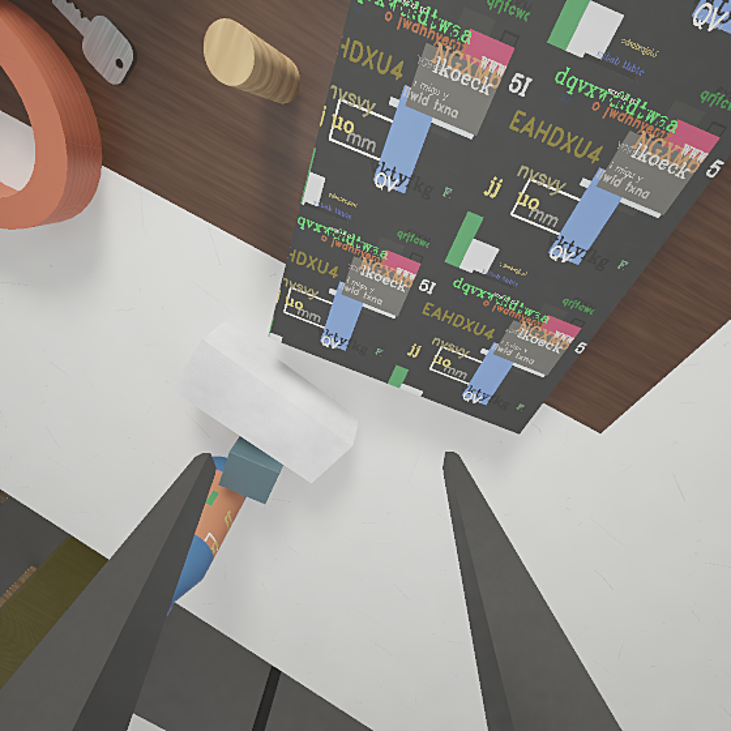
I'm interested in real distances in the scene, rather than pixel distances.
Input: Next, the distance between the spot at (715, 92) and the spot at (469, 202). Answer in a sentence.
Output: Measured point to point, the spot at (715, 92) and the spot at (469, 202) are 97 millimetres apart.
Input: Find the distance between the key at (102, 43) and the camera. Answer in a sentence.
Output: The z-distance from the camera to the key at (102, 43) is 185 millimetres.
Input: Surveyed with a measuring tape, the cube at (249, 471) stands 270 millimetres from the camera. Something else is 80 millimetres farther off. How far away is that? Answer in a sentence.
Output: Going by the figure you gave, it's 350 millimetres.
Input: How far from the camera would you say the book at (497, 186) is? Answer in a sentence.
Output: Relative to the camera, the book at (497, 186) sits at a depth of 176 millimetres.
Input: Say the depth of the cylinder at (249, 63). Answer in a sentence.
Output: The camera is separated from the cylinder at (249, 63) by 138 millimetres.
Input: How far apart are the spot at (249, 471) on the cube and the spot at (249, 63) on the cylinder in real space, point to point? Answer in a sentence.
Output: Going straight from the spot at (249, 471) on the cube to the spot at (249, 63) on the cylinder covers 231 millimetres.
